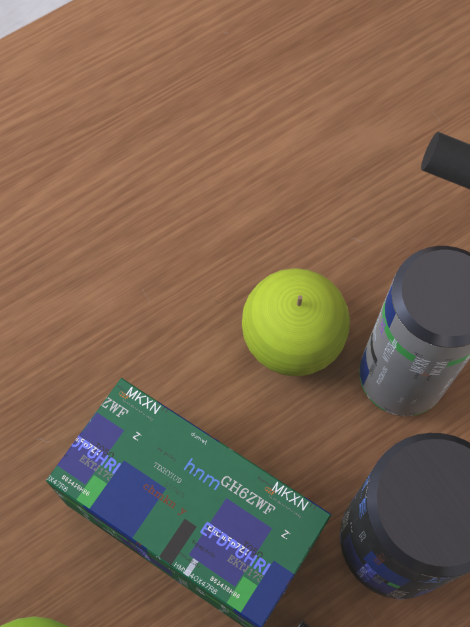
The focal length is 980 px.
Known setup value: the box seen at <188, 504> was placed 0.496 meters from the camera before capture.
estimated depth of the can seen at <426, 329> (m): 0.464
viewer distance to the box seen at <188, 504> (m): 0.496
